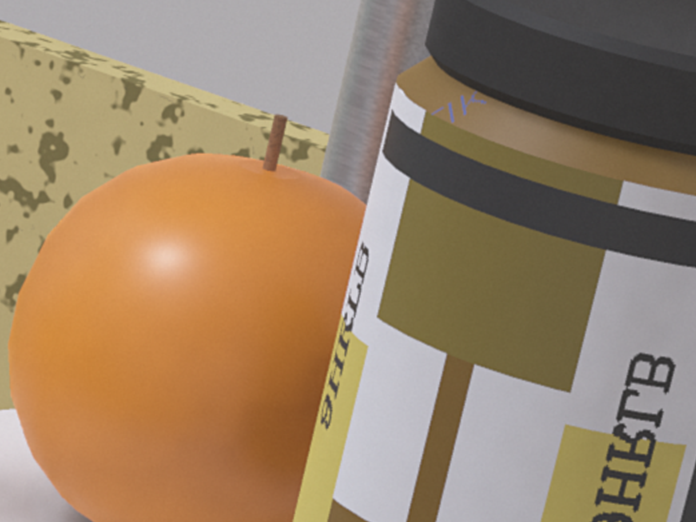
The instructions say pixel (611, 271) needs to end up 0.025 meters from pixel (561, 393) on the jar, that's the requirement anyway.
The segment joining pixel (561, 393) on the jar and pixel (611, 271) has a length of 0.021 meters.
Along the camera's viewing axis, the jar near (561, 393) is 0.611 meters out.
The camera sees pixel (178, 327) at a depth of 0.698 meters.
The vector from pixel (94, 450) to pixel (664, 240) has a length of 0.143 meters.
